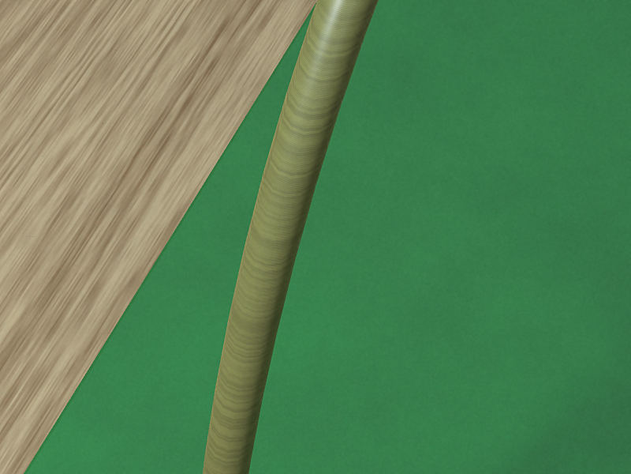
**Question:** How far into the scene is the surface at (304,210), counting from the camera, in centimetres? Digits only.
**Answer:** 43.7

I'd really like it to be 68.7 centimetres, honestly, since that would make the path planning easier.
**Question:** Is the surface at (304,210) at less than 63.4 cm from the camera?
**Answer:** yes

